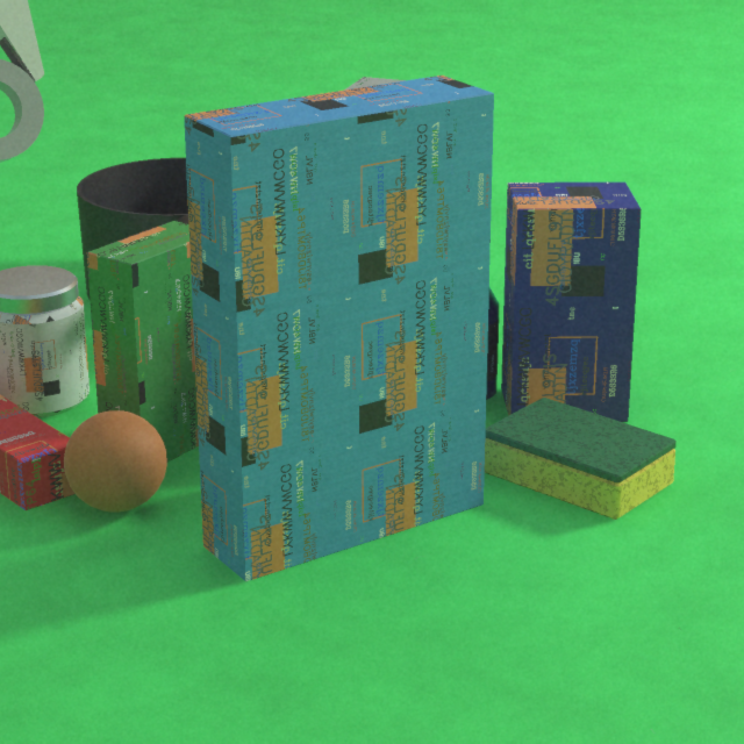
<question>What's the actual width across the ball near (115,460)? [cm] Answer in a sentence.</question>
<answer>The ball near (115,460) measures 6.5 cm across.</answer>
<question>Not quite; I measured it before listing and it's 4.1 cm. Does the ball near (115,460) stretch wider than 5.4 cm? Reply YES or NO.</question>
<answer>NO</answer>
